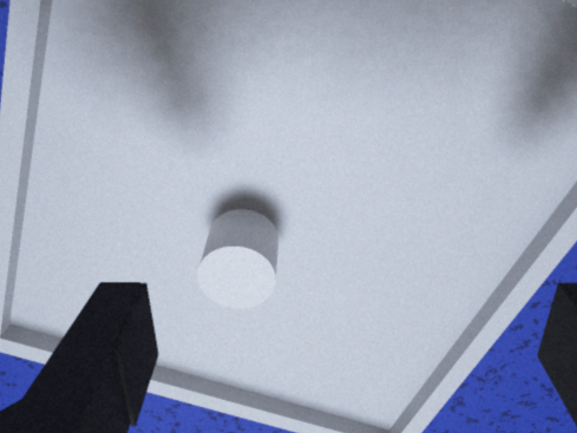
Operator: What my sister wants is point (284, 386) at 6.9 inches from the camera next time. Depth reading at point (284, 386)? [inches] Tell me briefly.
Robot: 7.8 inches, roughly.
